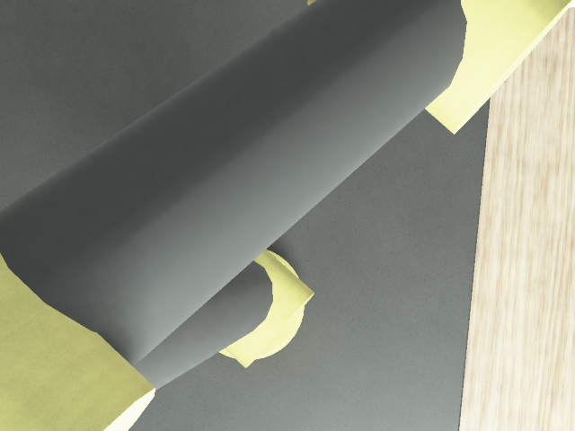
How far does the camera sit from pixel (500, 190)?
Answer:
~183.8 cm.
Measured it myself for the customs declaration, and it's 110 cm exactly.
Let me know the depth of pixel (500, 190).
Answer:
110 cm.
